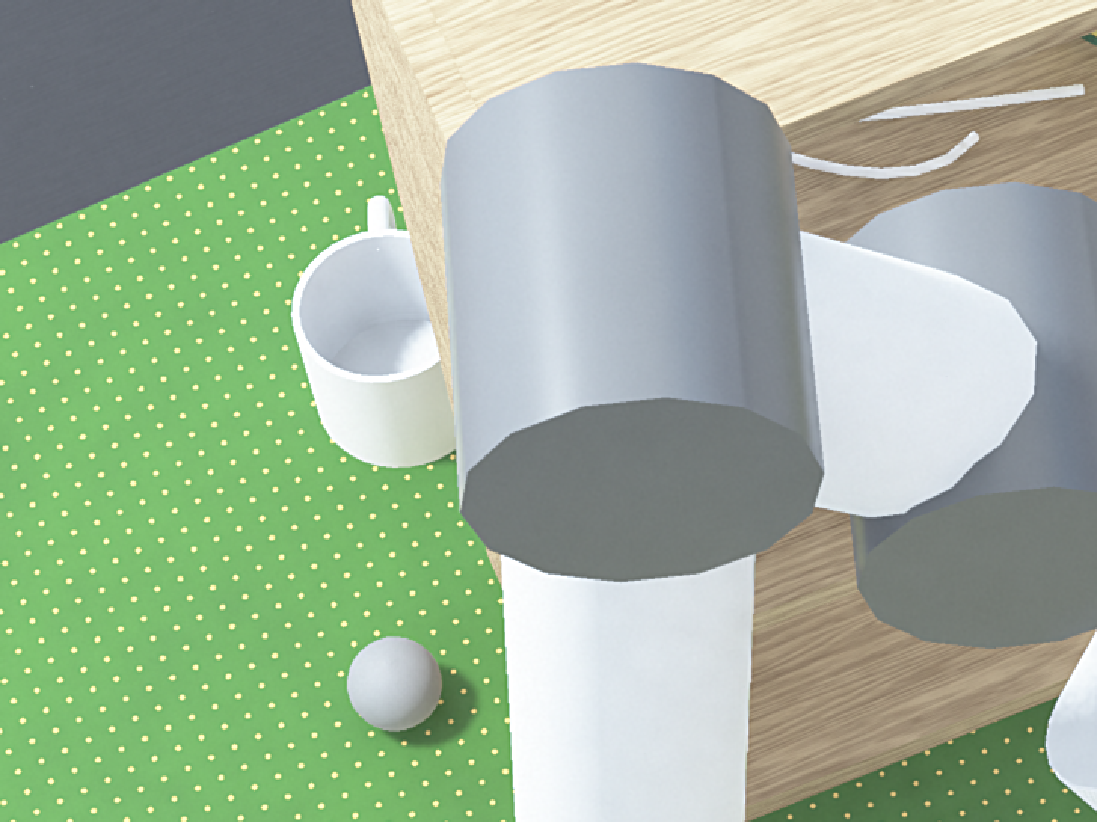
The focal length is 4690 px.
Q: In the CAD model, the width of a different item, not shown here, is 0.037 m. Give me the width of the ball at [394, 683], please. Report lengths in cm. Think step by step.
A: Distance ≈ 212.2 cm
Endpoints: (362, 716), (428, 650)
Span in pixels = √((428 − 362)² + (716 − 650)²) = 93 px
True span = distance × span in pixels / focal length = 212.2 × 93 / 4690 = 4.2 cm
